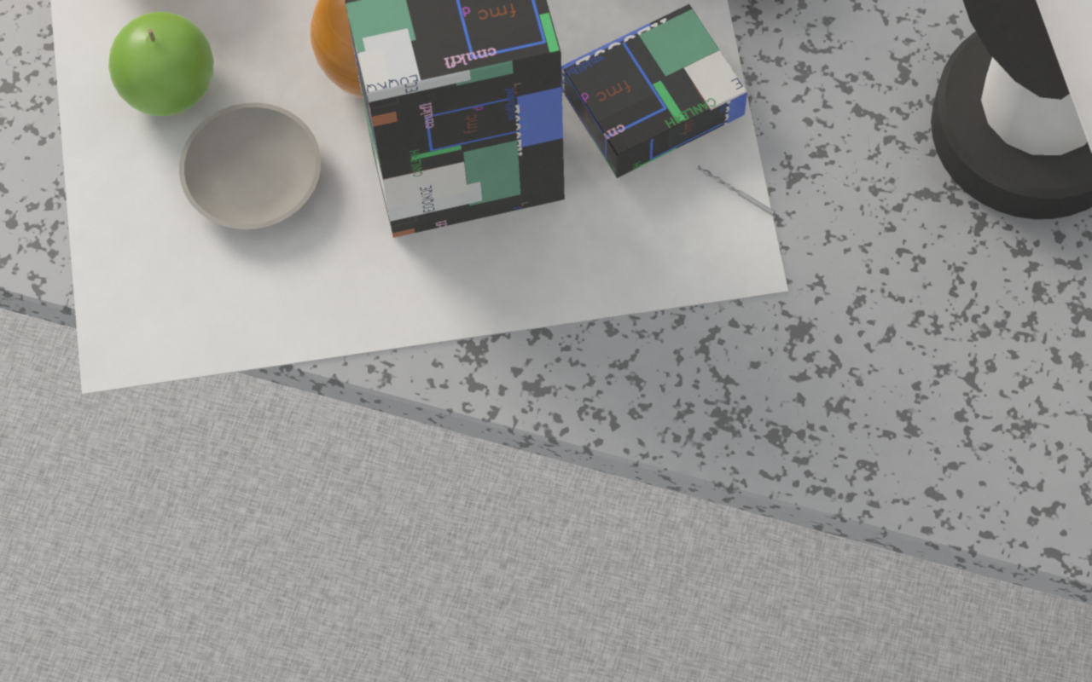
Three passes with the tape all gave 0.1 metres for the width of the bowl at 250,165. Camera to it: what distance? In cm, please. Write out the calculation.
Real size ≈ 10.0 cm (from the question)
Endpoints: (179, 165), (320, 165)
Size in the image = 320 - 179 = 141 px
Focal length ≈ 2380 px
Depth = focal length * real size / size in the image = 2380 * 10.0 / 141 = 168.8 cm
